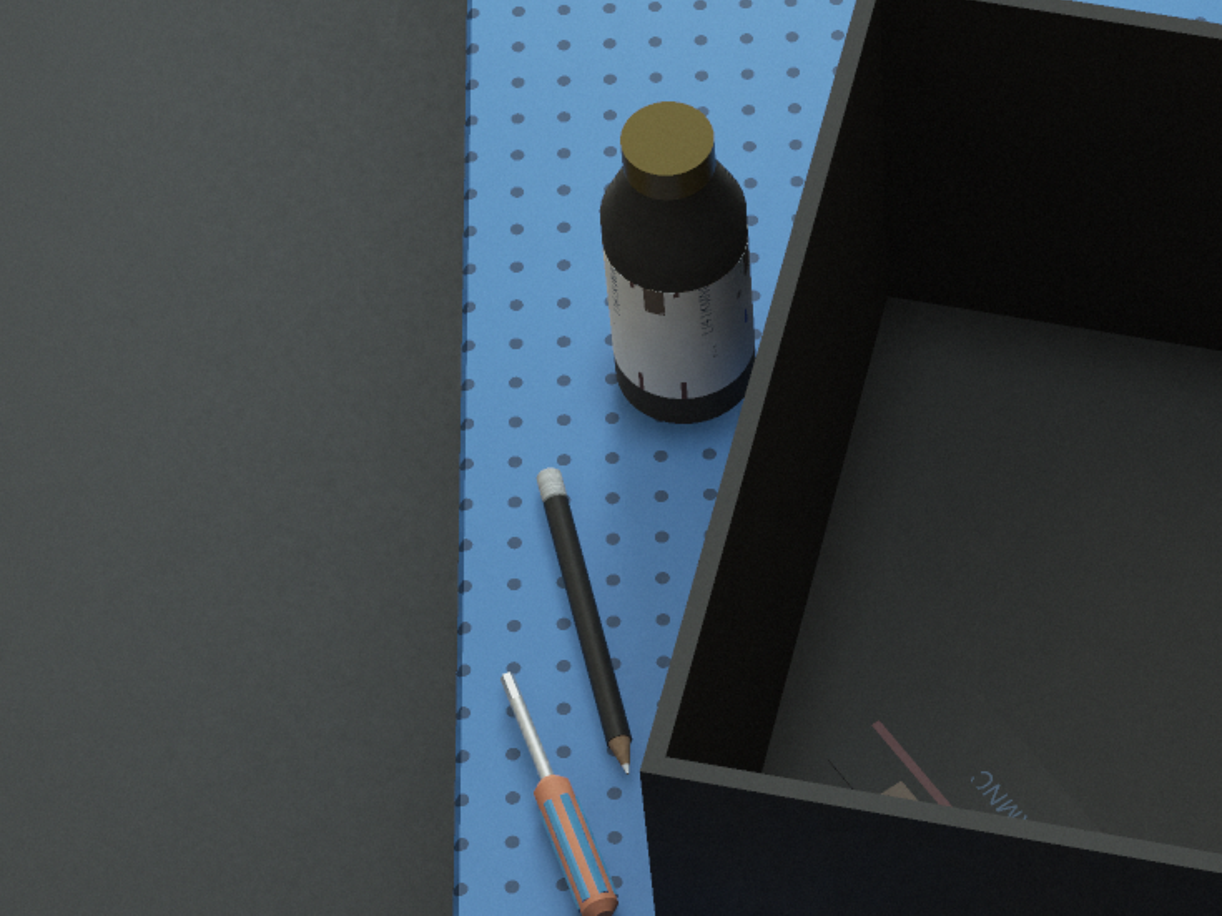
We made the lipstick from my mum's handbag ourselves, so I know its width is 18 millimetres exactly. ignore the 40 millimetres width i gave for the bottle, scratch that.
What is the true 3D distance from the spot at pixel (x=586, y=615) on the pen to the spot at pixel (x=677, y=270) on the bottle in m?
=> 0.12
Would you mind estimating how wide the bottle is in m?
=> 0.05
